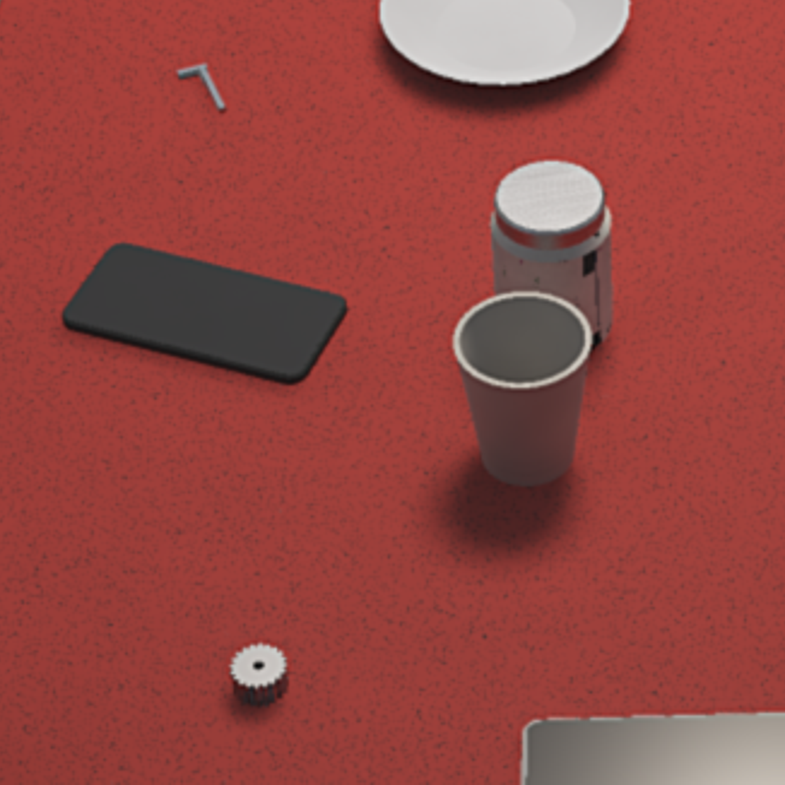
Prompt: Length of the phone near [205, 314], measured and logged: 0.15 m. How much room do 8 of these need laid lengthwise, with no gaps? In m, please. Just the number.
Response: 1.2

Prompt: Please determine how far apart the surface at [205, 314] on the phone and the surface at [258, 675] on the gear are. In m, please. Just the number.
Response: 0.28

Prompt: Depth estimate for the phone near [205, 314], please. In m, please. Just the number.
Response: 1.77

